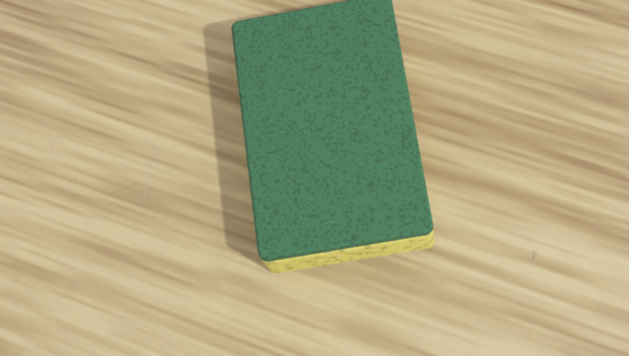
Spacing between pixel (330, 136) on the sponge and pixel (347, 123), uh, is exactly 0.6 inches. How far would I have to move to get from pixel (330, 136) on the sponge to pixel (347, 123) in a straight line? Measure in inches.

0.6 inches.

